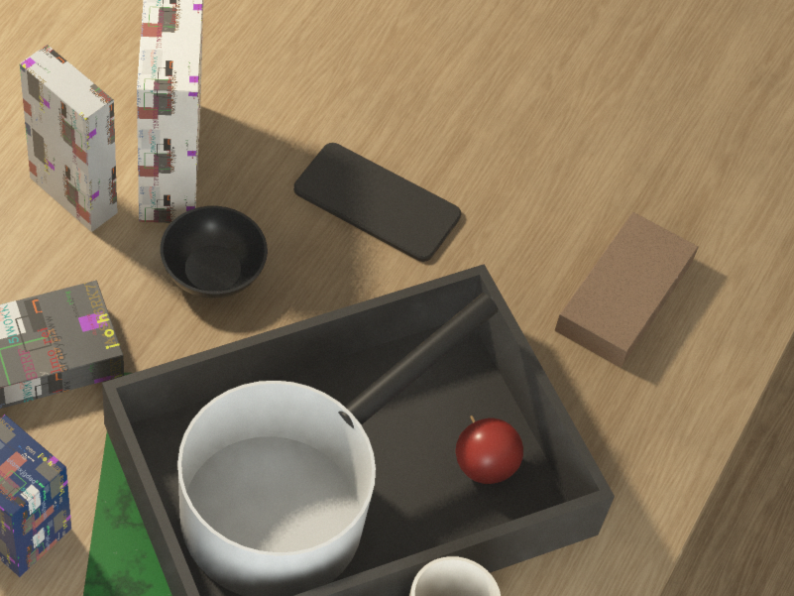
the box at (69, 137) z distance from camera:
1.77 m
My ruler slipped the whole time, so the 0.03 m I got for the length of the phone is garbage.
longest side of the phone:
0.16 m
